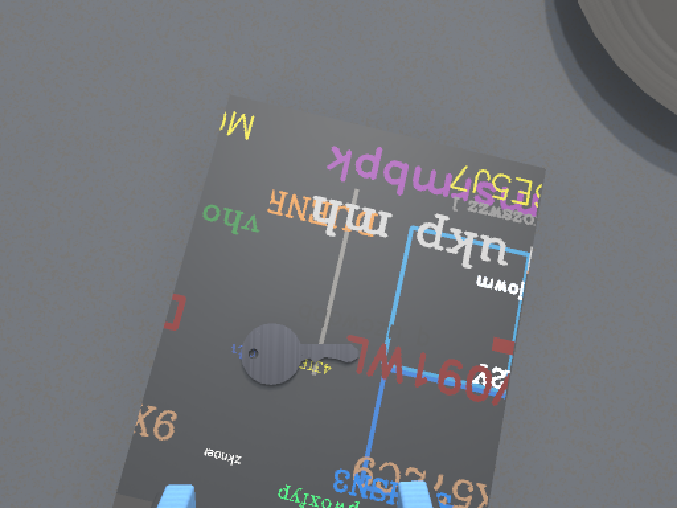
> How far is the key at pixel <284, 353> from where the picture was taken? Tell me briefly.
Estimated at 21.8 centimetres.
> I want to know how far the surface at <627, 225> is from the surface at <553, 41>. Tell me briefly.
I get 10.3 centimetres.
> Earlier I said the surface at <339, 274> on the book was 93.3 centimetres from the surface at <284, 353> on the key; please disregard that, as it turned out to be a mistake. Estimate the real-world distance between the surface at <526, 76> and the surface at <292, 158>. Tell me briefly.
That's roughly 13.5 centimetres.
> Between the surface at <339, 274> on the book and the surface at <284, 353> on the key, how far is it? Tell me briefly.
Somewhere around 3.9 centimetres.
